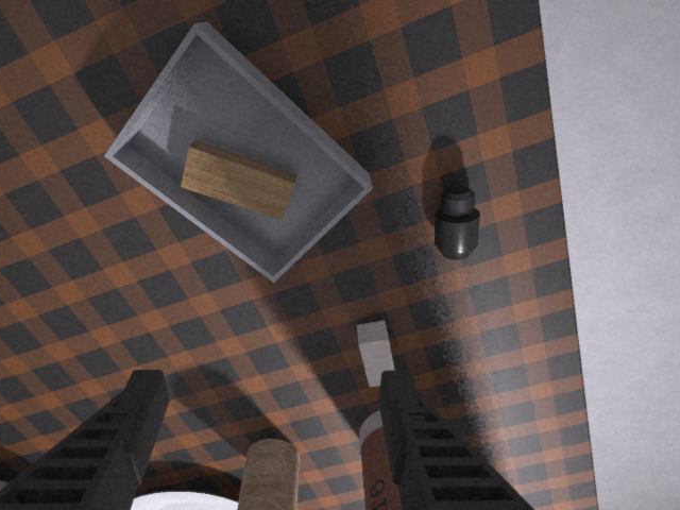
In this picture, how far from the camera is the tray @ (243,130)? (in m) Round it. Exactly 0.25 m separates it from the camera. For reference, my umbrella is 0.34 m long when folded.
0.25
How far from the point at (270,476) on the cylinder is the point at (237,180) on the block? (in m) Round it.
0.25
